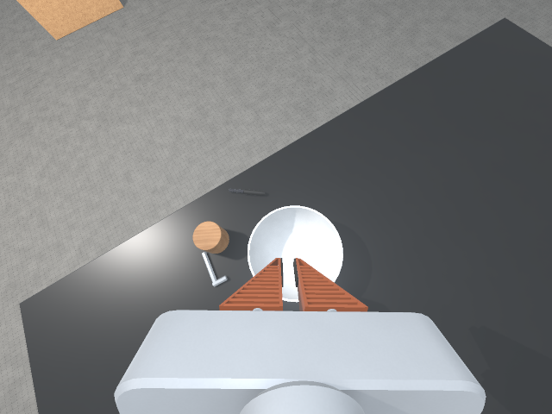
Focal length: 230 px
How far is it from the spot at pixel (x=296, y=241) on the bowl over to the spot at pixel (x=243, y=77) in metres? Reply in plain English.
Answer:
The vector from the spot at pixel (x=296, y=241) on the bowl to the spot at pixel (x=243, y=77) has a length of 1.385 meters.
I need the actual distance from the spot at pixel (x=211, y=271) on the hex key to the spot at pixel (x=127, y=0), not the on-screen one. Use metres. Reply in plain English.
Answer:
The spot at pixel (x=211, y=271) on the hex key and the spot at pixel (x=127, y=0) are 2.501 meters apart.
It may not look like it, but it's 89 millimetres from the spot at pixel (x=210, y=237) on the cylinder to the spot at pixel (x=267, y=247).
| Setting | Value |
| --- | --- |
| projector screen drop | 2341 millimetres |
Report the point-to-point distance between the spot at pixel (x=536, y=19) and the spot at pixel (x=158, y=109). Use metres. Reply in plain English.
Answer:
The straight-line distance between the spot at pixel (x=536, y=19) and the spot at pixel (x=158, y=109) is 2.146 meters.
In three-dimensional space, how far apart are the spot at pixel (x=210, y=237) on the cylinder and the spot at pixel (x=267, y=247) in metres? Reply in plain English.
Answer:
Between the spot at pixel (x=210, y=237) on the cylinder and the spot at pixel (x=267, y=247), the distance is 0.089 meters.
